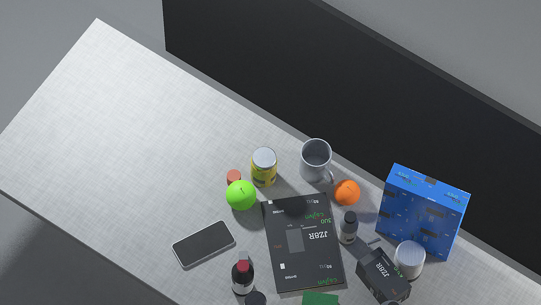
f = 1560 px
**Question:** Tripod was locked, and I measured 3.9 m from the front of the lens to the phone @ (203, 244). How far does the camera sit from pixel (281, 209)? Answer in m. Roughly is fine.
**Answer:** 3.9

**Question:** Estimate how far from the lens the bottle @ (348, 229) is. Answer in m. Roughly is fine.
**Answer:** 3.8

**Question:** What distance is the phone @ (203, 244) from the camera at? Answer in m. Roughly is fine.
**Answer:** 3.9

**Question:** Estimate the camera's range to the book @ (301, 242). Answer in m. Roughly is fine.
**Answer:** 3.9

